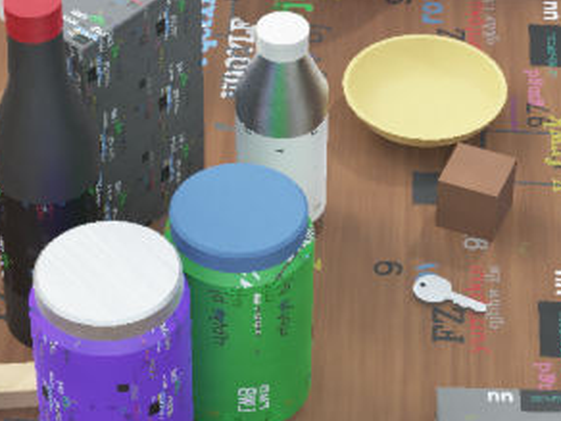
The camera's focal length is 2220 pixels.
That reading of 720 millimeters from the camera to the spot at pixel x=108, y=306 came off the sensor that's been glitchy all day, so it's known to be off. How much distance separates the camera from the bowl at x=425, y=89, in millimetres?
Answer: 1446
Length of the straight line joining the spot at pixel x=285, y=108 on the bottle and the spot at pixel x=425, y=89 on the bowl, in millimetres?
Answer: 201
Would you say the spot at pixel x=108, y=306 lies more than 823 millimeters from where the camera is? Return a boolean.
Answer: true
